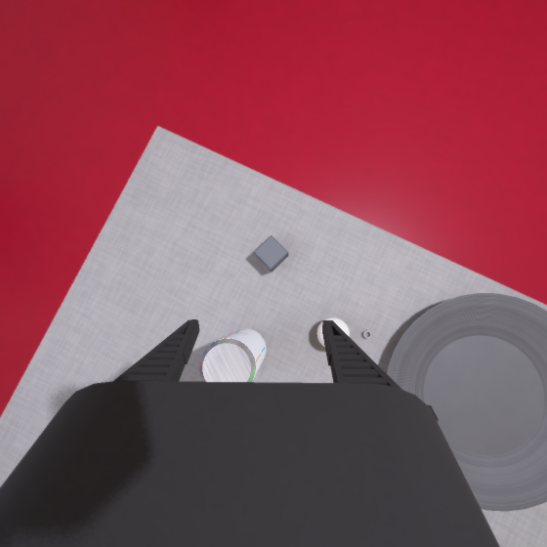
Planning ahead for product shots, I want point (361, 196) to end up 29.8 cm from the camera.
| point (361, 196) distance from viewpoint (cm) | 133.9 |
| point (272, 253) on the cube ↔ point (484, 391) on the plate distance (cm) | 31.8 |
